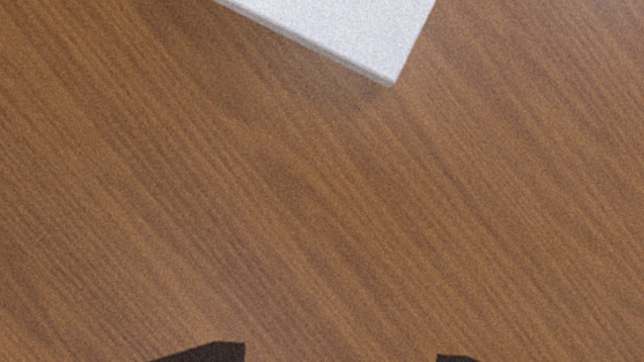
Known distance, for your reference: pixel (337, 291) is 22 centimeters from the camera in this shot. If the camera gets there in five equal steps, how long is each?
4.4 centimeters
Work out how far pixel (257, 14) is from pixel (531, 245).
12.8 centimeters
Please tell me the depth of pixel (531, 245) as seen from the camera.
21.6 centimeters
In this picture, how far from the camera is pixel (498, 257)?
21.7 centimeters
